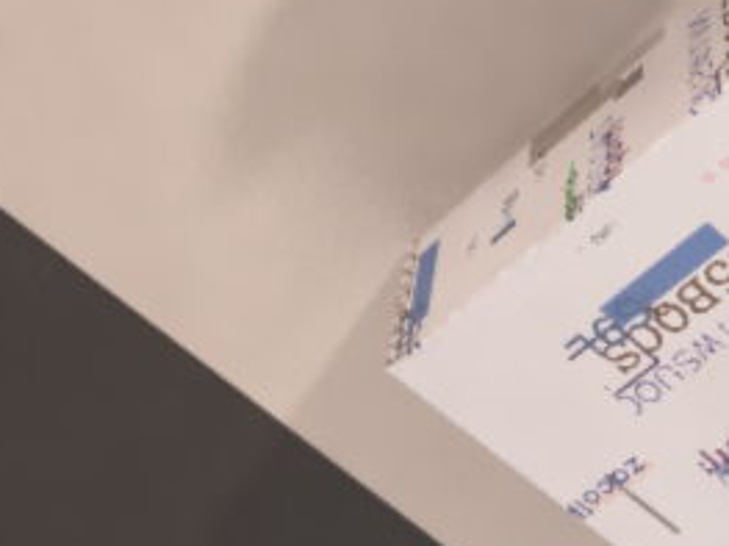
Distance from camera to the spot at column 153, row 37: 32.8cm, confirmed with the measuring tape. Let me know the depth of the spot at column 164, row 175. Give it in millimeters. 343 millimetres
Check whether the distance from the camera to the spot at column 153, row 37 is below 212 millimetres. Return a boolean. false
